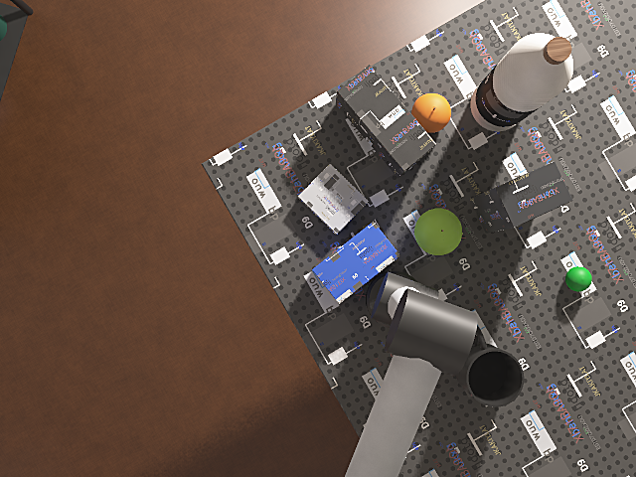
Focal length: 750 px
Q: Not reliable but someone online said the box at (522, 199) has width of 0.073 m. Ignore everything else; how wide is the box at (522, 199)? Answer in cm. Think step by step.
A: Distance from the camera ≈ 102.9 cm
Endpoints: (512, 180), (530, 219)
Size in pixels = √((530 - 512)² + (219 - 180)²) = 43 px
Real size = distance from the camera · size in pixels / focal length = 102.9 · 43 / 750 = 5.9 cm
